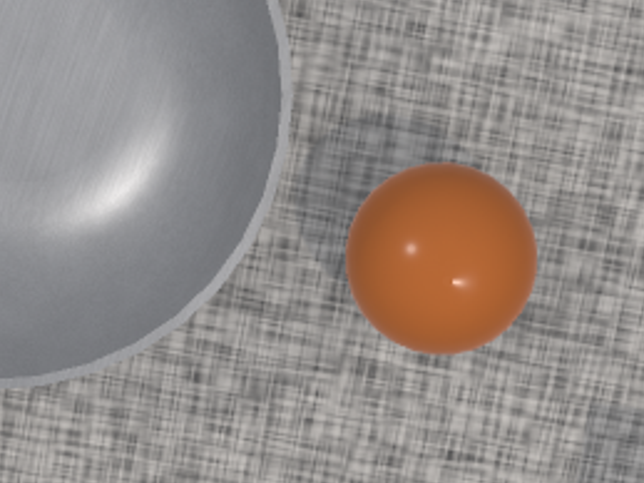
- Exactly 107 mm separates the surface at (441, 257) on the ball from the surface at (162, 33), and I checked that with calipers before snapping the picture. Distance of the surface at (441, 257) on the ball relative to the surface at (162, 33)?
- 107 mm
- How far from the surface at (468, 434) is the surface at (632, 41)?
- 130 mm
